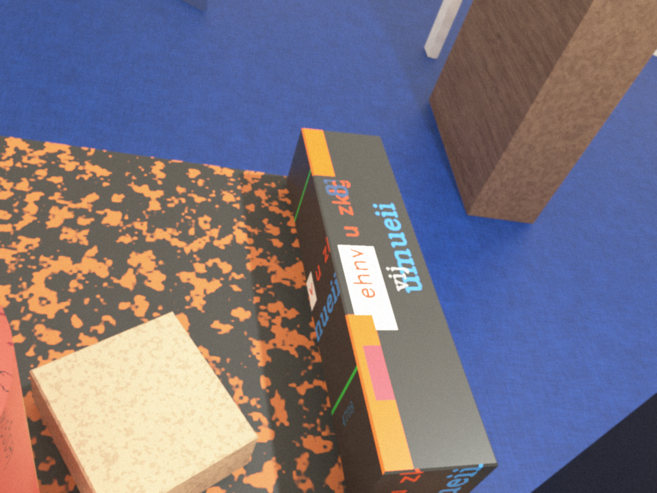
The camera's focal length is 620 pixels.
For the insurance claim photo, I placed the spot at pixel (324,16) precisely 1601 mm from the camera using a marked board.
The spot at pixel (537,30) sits 1025 mm from the camera.
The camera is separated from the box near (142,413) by 165 mm.
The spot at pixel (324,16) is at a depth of 1601 mm.
